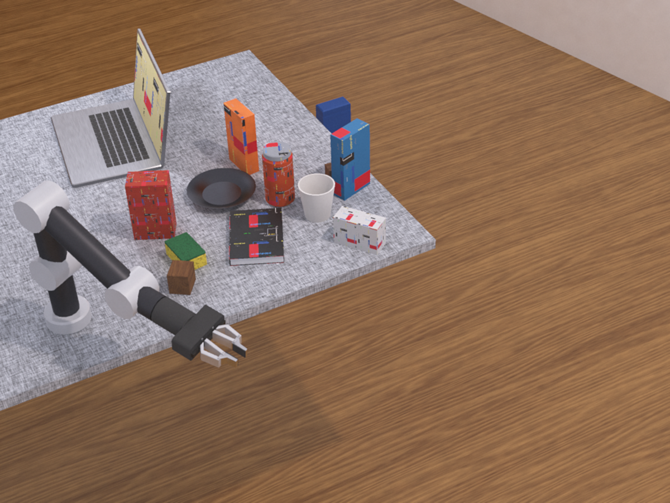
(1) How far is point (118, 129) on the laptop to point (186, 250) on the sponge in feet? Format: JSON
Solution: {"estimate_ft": 2}
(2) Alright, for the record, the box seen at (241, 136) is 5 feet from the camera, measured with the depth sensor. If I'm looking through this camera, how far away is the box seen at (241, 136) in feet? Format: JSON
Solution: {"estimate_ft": 5}
